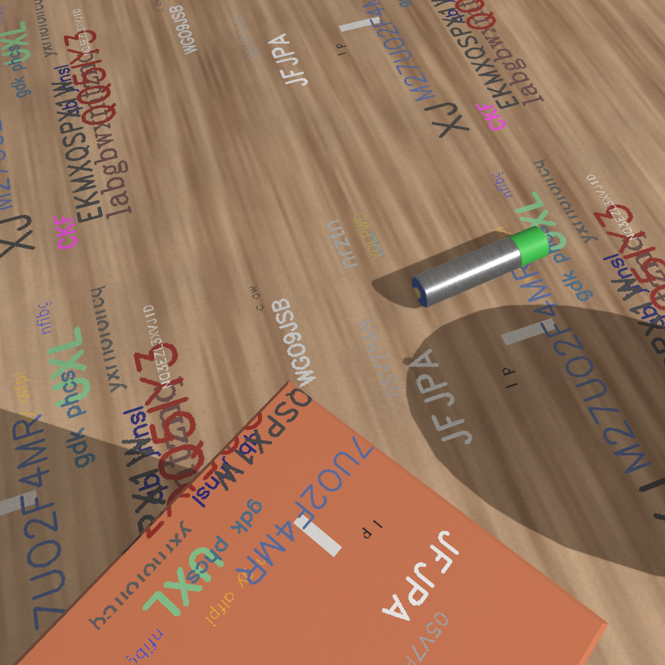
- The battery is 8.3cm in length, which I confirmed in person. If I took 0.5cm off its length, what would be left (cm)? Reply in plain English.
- That comes to 7.8cm.
